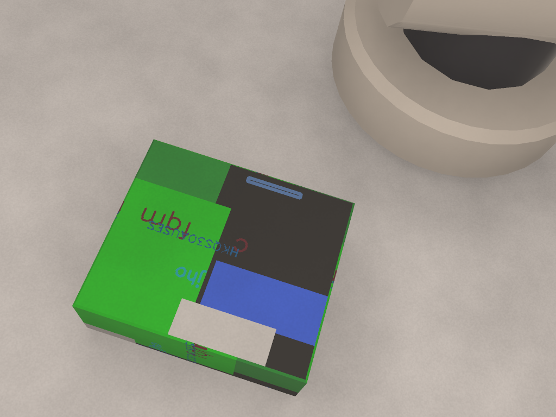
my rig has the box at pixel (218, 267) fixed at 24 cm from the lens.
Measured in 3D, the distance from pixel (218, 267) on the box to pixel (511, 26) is 16 cm.
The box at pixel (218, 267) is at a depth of 24 cm.
